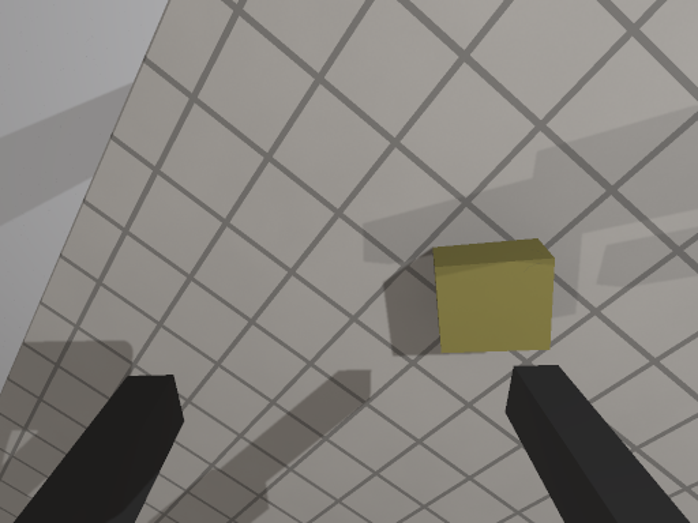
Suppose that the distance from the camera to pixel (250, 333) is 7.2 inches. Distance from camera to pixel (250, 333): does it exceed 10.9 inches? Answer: No
